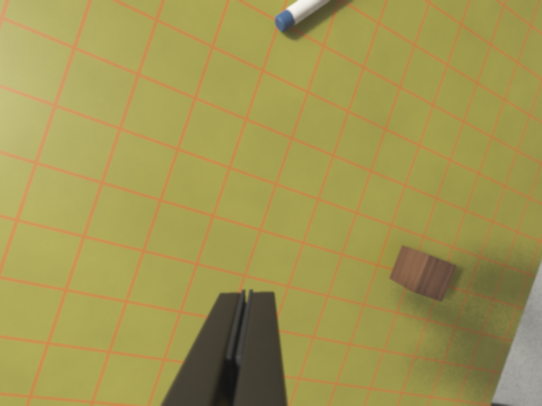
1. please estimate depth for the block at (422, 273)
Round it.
Maybe 19 centimeters.
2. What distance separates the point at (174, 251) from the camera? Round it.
Estimated at 18 centimeters.
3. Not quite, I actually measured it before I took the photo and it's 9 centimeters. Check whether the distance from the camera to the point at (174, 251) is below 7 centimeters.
no
